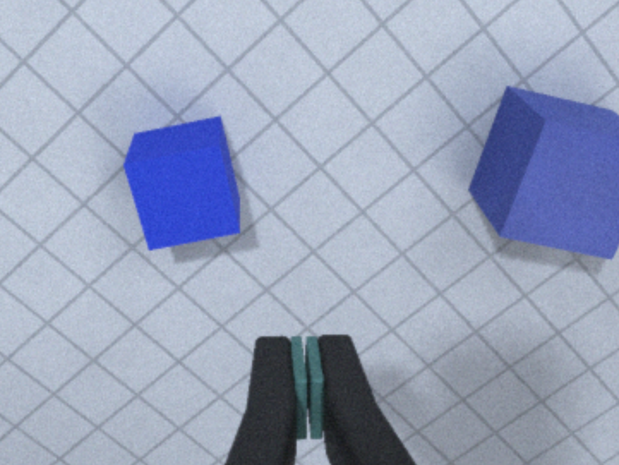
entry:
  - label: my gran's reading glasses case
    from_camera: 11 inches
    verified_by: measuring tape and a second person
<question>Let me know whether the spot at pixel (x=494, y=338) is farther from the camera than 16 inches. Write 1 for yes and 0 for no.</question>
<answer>0</answer>
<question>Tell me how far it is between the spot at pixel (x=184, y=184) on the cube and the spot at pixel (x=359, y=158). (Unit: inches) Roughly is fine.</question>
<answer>3</answer>
